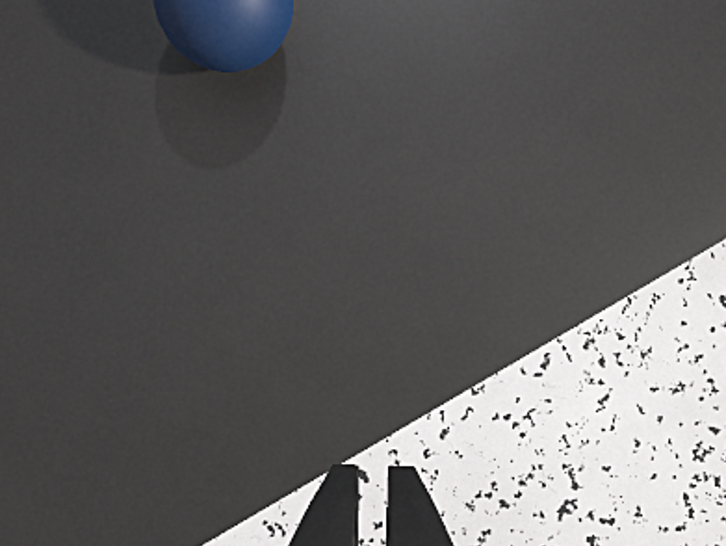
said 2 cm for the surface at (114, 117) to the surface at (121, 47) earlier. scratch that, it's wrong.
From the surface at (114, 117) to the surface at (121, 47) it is 2.4 cm.
